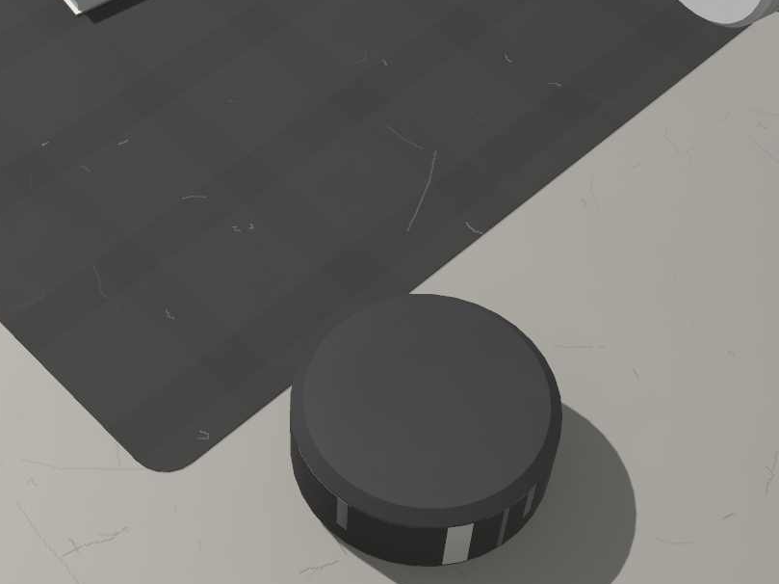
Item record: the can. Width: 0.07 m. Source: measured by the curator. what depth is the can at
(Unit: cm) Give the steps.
True size = 7.0 cm (as stated)
Edge pixels: (290, 430), (560, 430)
Size in the image = 560 - 290 = 270 px
Focal length ≈ 1570 px
Distance from the camera = focal length × true size / size in the image = 1570 × 7.0 / 270 = 40.7 cm
